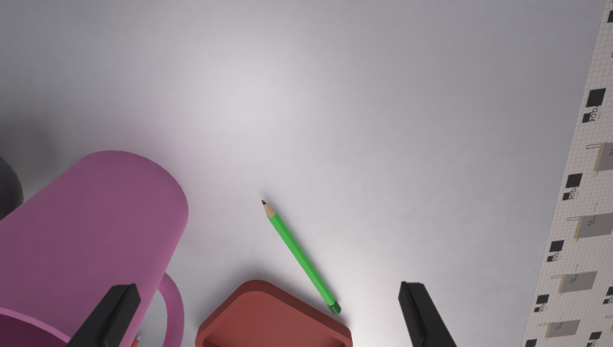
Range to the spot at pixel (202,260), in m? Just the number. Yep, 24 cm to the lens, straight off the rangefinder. 0.24
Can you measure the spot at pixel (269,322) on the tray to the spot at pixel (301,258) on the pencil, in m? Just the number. 0.073
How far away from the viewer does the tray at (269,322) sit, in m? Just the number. 0.267
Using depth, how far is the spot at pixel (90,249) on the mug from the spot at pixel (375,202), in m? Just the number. 0.156
